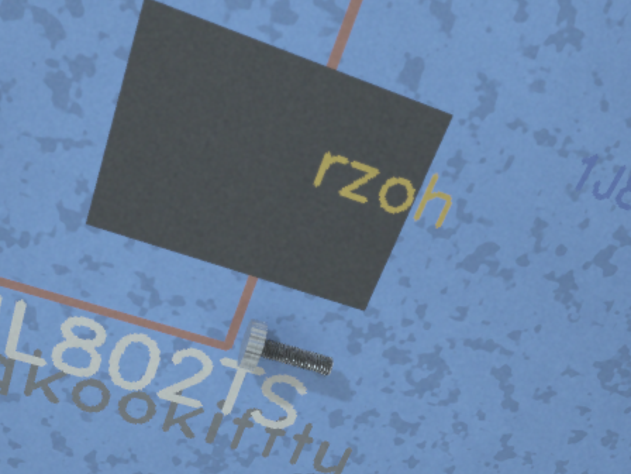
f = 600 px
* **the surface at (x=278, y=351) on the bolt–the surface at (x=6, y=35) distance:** 11cm
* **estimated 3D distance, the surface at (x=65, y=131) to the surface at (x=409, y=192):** 9cm
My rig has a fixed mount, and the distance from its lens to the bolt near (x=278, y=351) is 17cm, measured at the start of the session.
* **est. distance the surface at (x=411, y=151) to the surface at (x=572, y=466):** 12cm
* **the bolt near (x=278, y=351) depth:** 17cm
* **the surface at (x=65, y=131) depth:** 15cm
